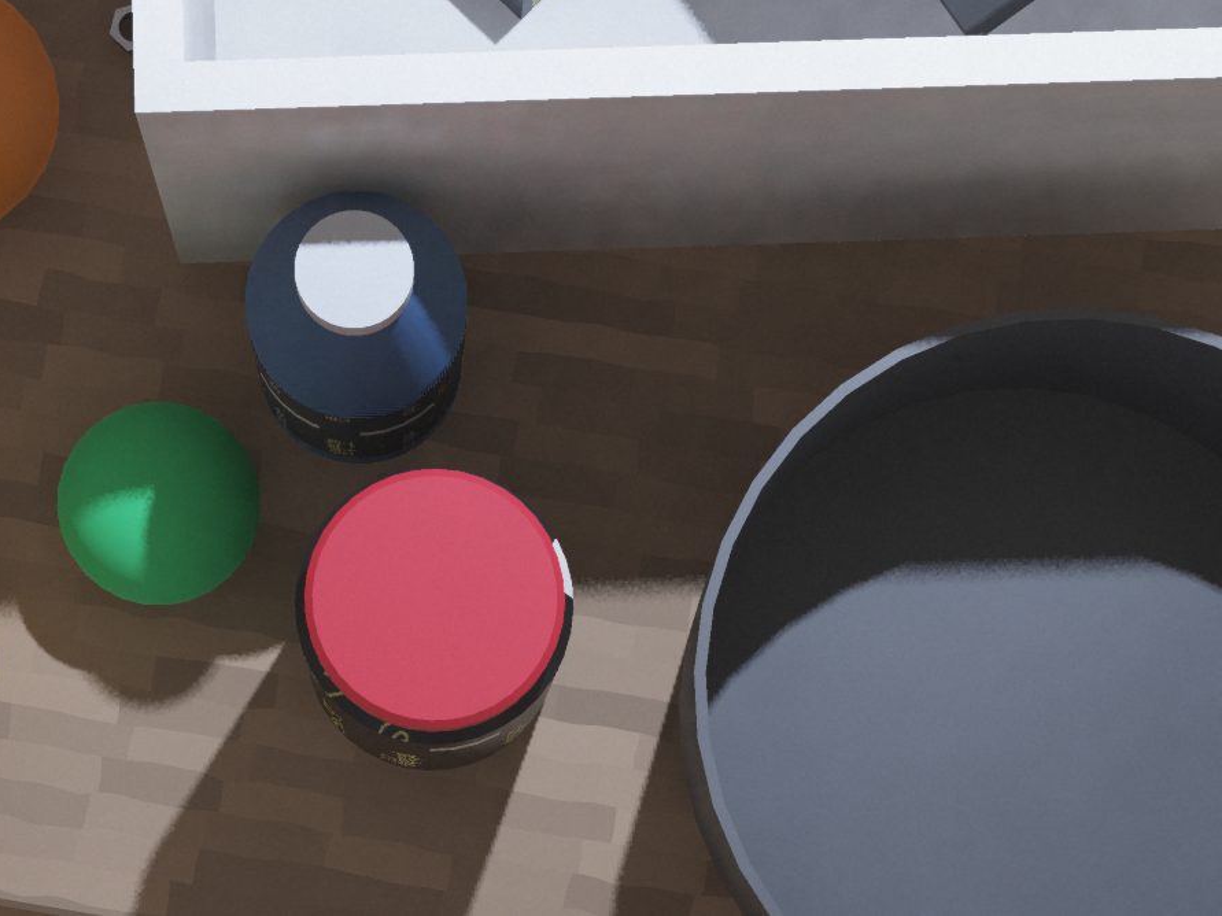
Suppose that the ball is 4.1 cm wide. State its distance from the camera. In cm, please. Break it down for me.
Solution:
True span ~ 4.1 cm (from the question)
Edges: (58, 503), (259, 503)
Span in pixels = 259 - 58 = 201 px
Focal length ~ 4500 px
Depth = focal length * true span / span in pixels = 4500 * 4.1 / 201 = 91.8 cm
